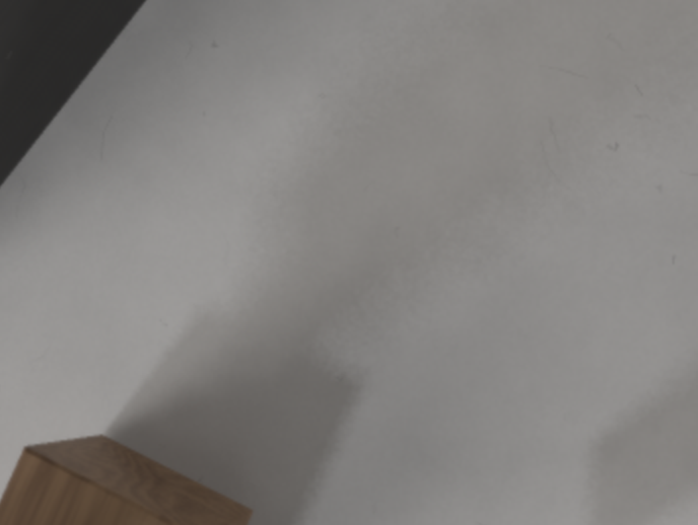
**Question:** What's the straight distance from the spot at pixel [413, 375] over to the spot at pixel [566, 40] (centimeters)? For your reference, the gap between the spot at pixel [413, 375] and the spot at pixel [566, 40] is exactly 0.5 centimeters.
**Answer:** It looks closer to 6.7 centimeters, so I'd double-check that 0.5 centimeters.

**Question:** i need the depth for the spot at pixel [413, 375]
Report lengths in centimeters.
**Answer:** 16.6 centimeters

